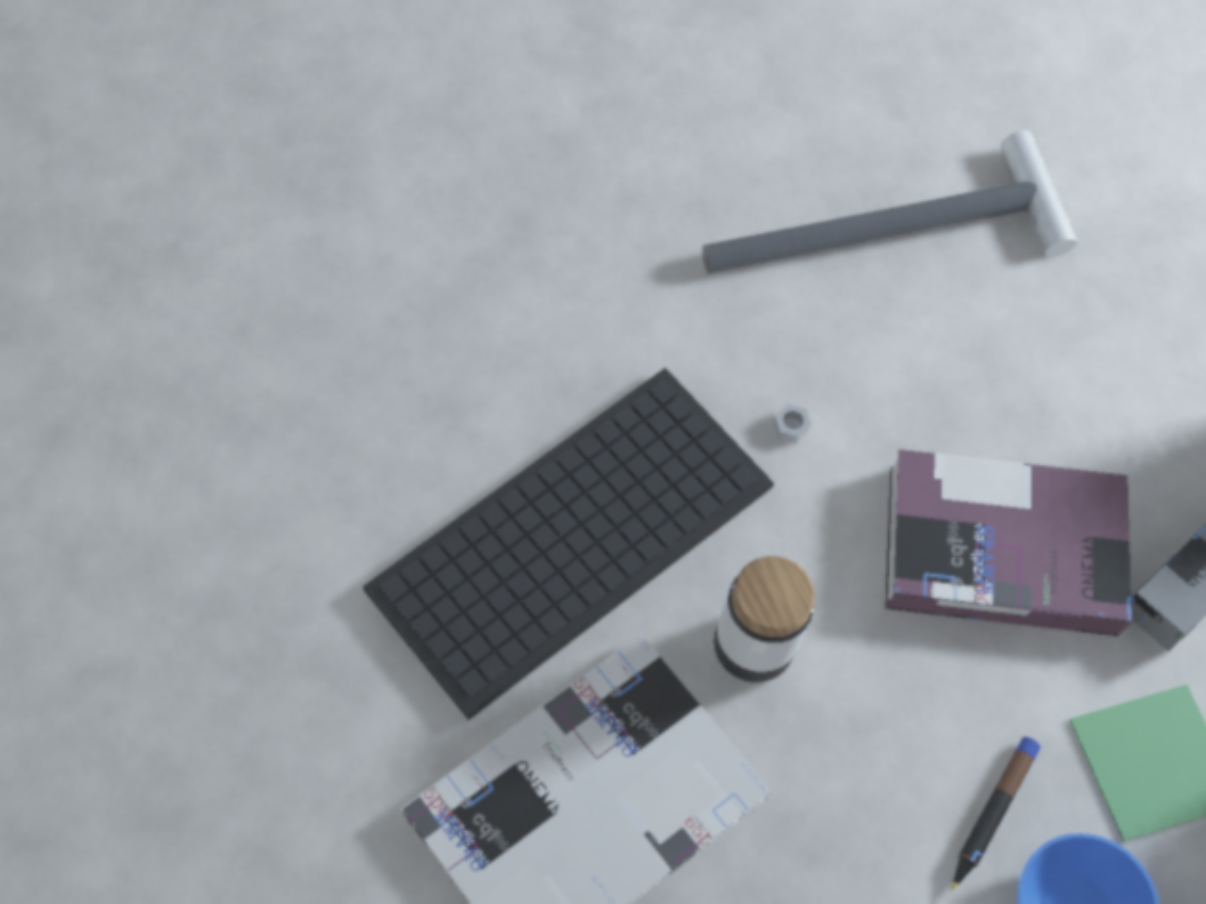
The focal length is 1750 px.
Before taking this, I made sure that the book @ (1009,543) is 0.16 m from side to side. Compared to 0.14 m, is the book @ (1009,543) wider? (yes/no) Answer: Yes
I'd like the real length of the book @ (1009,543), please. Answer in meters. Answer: 0.23 m
